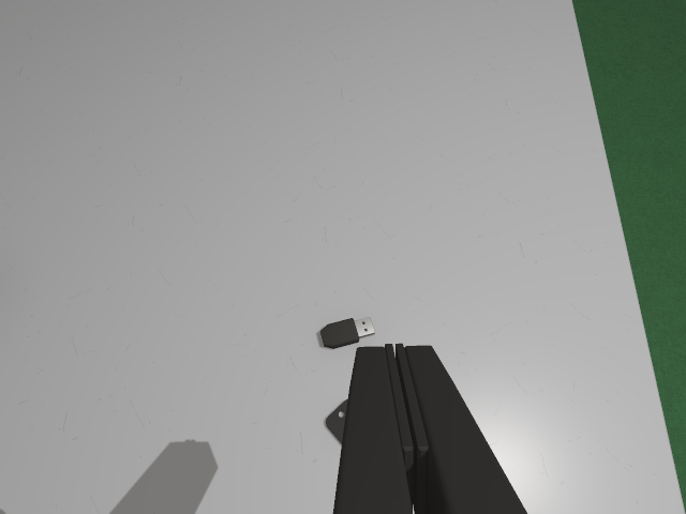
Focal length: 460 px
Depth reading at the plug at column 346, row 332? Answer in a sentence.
Along the camera's viewing axis, the plug at column 346, row 332 is 318 millimetres out.
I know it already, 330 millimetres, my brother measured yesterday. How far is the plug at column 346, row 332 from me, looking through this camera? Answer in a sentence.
The camera sees the plug at column 346, row 332 at a depth of 330 millimetres.
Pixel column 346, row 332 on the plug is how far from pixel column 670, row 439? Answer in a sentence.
A straight line from pixel column 346, row 332 on the plug to pixel column 670, row 439 would be 1172 millimetres long.
